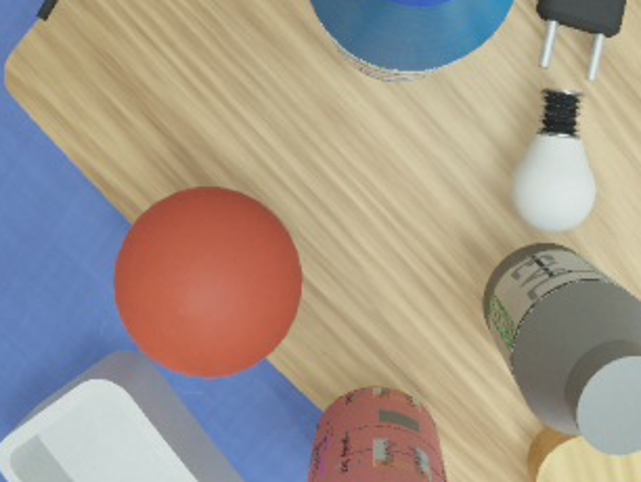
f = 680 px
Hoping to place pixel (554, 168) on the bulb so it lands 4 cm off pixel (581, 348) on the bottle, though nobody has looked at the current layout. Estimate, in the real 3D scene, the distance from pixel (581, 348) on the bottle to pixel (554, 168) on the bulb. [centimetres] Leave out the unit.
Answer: 7.3
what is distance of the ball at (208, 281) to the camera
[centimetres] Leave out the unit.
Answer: 20.4
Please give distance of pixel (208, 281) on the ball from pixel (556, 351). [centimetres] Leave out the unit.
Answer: 10.5
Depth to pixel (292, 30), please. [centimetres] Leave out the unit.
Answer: 25.1
